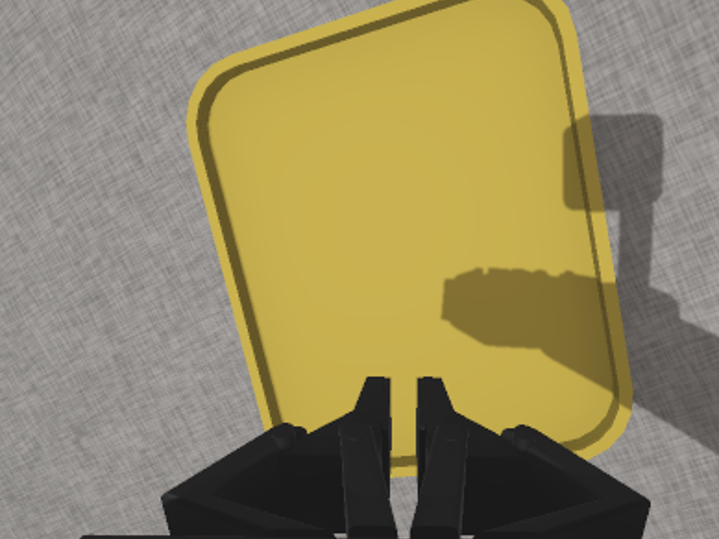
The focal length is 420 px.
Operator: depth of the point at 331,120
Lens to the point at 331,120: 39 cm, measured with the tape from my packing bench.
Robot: 39 cm
